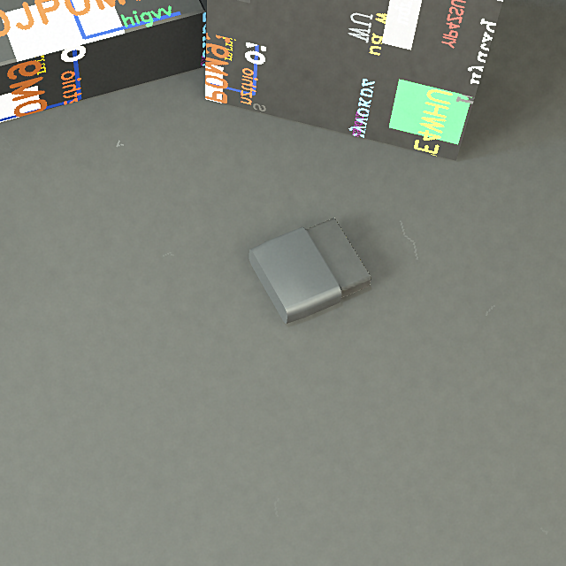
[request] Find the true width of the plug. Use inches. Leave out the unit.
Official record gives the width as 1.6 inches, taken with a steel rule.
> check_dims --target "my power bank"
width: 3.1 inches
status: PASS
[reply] 1.6
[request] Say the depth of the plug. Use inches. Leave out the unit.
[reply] 22.8
